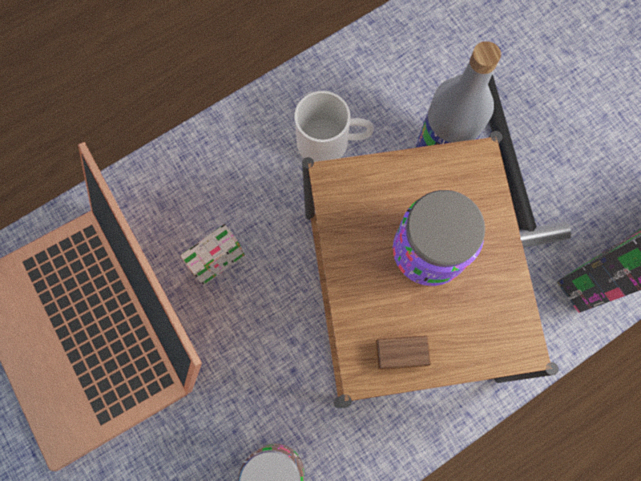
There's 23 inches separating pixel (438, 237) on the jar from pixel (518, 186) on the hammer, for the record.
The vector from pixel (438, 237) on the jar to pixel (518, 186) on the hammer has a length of 23 inches.
